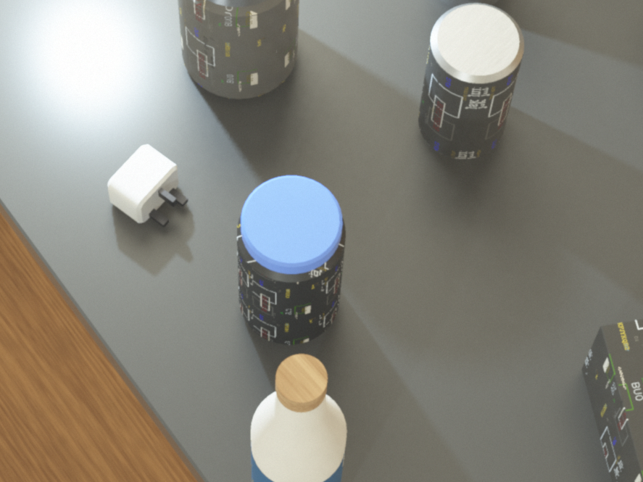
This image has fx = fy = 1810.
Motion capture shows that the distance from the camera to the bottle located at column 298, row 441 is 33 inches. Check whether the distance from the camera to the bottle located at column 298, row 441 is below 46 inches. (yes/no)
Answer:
yes
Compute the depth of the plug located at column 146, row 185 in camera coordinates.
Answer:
The depth is 40 inches.
